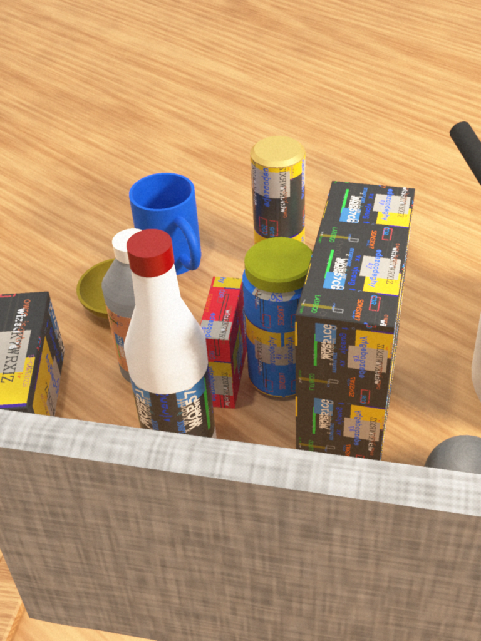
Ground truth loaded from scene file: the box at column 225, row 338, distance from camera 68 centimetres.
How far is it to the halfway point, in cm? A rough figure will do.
34 centimetres
